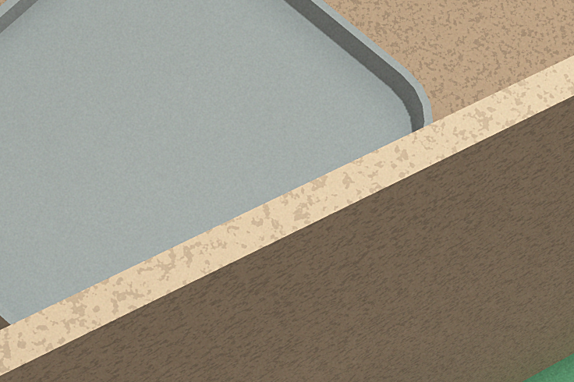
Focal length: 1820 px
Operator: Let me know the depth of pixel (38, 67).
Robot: Around 481 mm.
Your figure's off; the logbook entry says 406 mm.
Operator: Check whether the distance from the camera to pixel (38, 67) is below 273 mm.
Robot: No.
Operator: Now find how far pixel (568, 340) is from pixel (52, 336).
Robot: Straight line: 210 mm.
